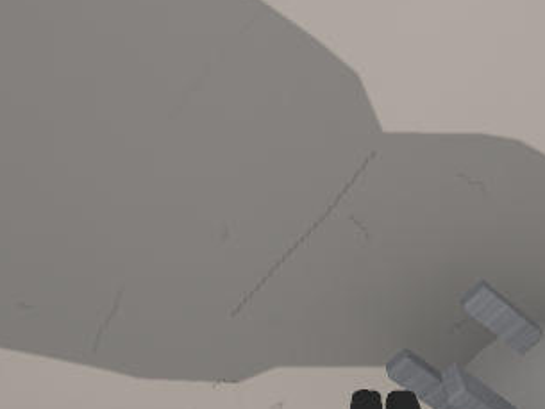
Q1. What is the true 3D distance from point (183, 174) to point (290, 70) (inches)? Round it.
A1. 1

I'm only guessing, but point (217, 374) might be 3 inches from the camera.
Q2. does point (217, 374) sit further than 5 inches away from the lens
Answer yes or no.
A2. Yes.

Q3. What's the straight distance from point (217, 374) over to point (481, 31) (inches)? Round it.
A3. 4

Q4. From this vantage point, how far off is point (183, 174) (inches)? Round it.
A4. 6

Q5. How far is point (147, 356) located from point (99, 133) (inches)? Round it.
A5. 2

